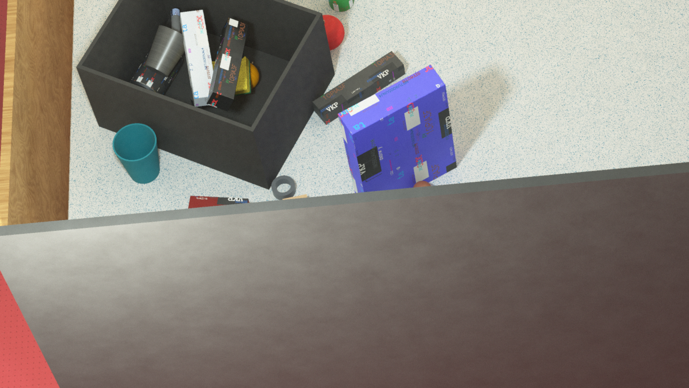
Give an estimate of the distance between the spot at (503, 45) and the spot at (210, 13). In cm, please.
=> about 61 cm
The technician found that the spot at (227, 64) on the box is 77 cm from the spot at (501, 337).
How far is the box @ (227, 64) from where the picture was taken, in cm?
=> about 448 cm
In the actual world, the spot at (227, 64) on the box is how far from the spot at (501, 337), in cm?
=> 77 cm
